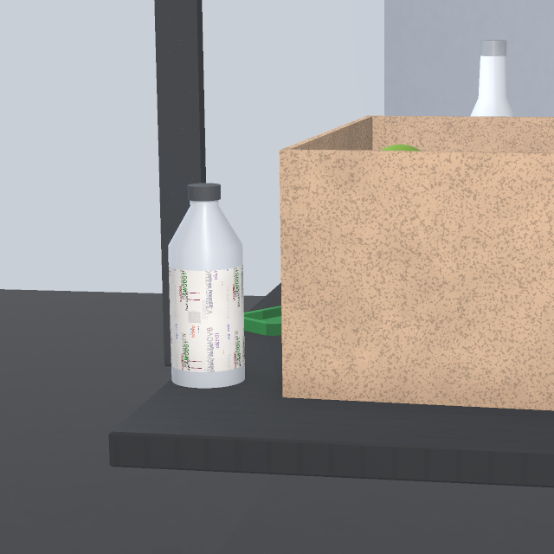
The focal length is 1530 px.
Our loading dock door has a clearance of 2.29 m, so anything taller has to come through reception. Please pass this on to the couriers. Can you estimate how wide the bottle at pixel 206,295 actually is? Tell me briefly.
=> Measured across, the bottle at pixel 206,295 comes to 0.07 m.
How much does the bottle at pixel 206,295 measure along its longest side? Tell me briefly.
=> The true length of the bottle at pixel 206,295, not its pixel size, is 0.18 m.
